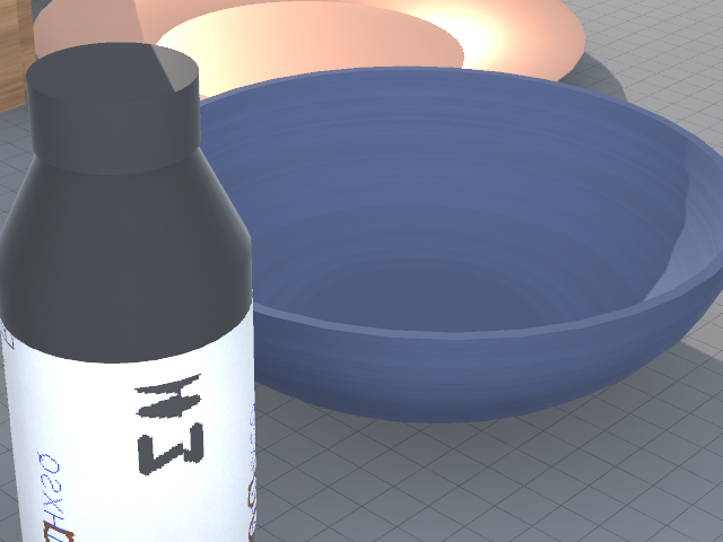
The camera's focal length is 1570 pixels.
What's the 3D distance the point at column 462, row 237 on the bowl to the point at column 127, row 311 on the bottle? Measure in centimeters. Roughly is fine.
about 20 centimeters
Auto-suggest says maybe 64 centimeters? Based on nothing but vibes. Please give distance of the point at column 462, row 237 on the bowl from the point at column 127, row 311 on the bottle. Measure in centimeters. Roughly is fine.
about 20 centimeters
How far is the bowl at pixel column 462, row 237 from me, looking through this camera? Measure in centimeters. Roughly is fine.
about 45 centimeters
